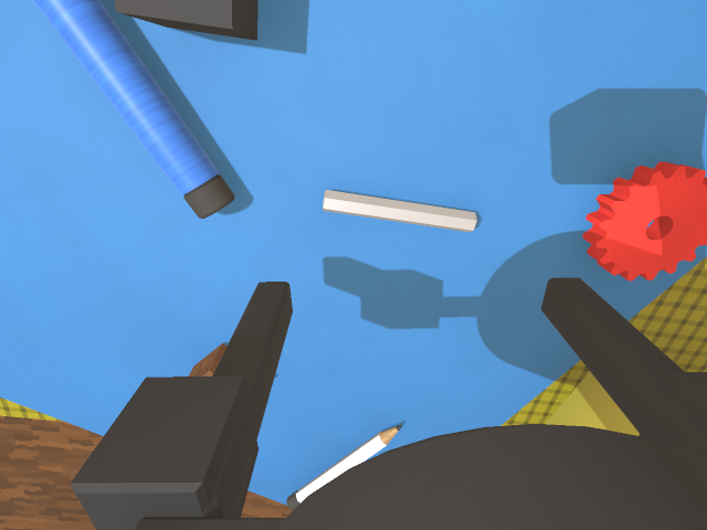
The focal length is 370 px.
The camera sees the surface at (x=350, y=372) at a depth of 19.5 cm.
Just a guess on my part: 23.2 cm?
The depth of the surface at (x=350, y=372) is 19.5 cm.
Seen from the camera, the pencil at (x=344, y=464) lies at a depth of 21.9 cm.
